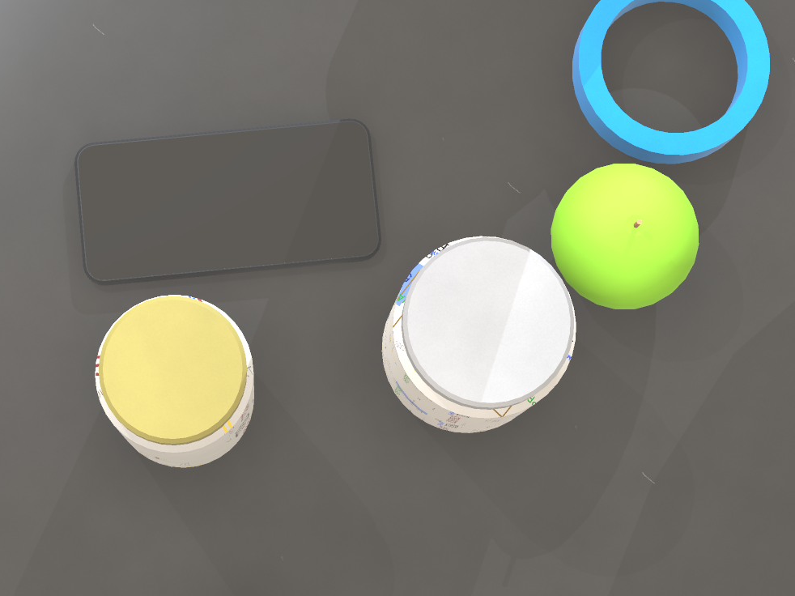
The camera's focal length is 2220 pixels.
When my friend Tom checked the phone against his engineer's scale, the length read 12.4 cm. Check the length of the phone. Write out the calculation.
True size = 12.4 cm (your figure)
So the length is 12.4 cm.
